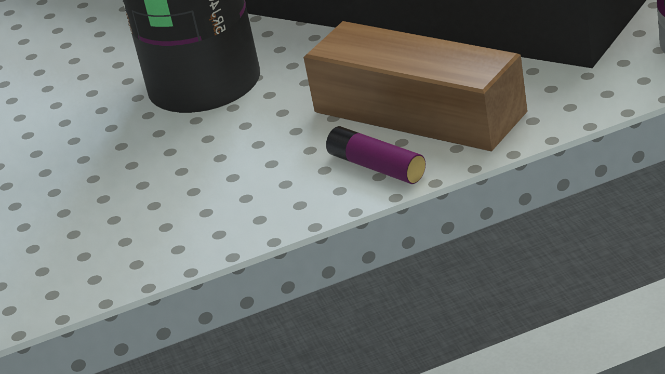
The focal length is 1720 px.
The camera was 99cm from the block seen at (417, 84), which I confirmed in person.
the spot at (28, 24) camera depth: 121.2cm
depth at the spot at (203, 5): 103.9cm
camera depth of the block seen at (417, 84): 99cm
